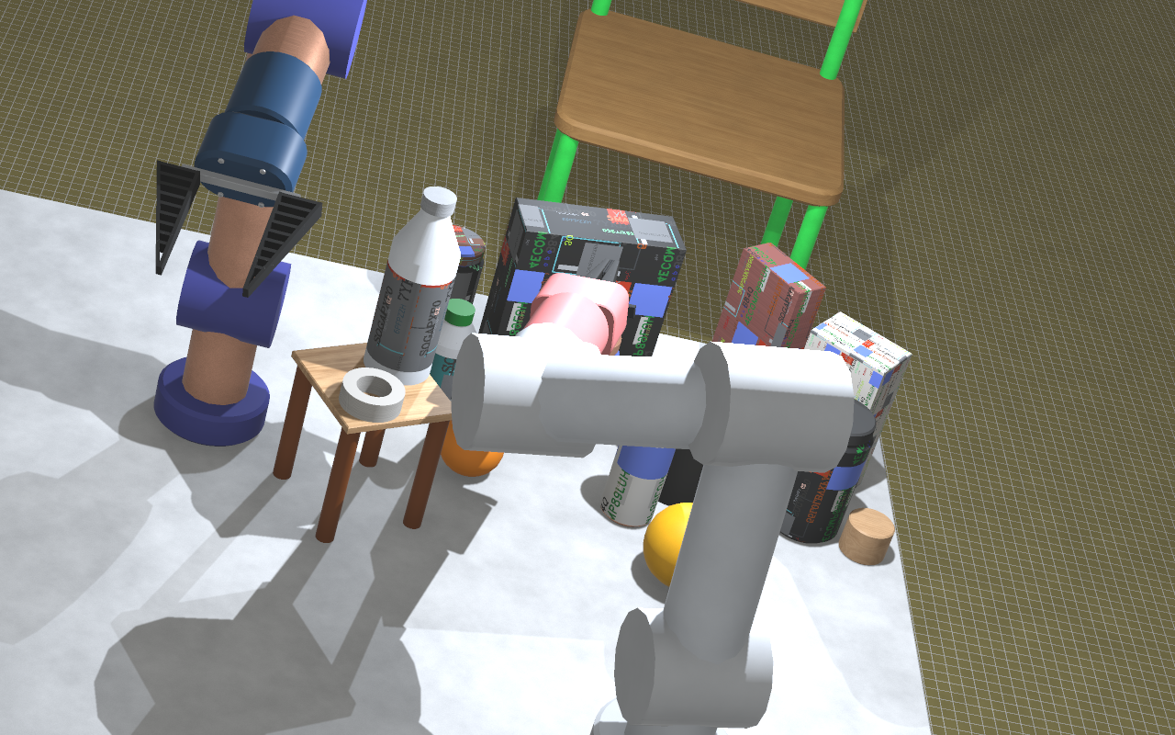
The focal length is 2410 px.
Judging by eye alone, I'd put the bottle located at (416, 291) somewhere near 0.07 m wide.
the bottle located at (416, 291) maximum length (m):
0.18
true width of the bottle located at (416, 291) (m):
0.06
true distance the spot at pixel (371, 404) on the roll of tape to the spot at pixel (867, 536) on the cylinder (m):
0.54
